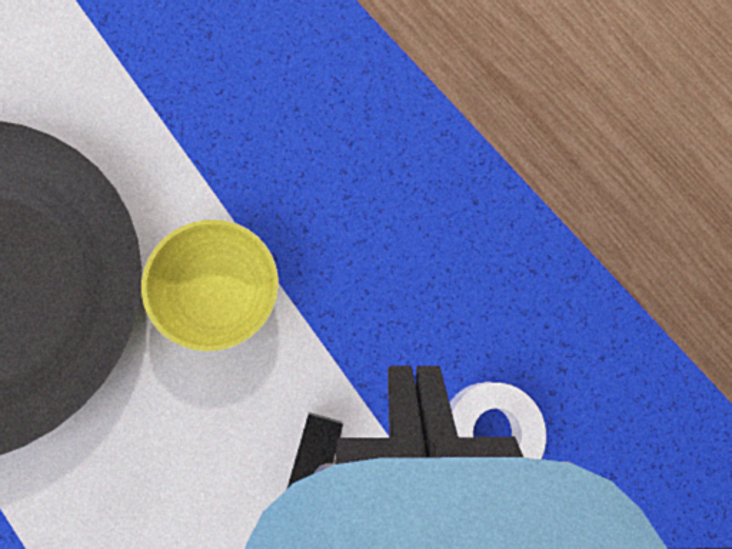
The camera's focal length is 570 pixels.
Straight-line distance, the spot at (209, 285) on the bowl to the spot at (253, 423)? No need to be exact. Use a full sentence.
The segment joining the spot at (209, 285) on the bowl and the spot at (253, 423) has a length of 4 inches.

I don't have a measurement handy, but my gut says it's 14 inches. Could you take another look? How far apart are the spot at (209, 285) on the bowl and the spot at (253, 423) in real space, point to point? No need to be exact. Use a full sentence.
Between the spot at (209, 285) on the bowl and the spot at (253, 423), the distance is 4 inches.

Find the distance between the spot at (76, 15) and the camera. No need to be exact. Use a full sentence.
Along the camera's viewing axis, the spot at (76, 15) is 16 inches out.

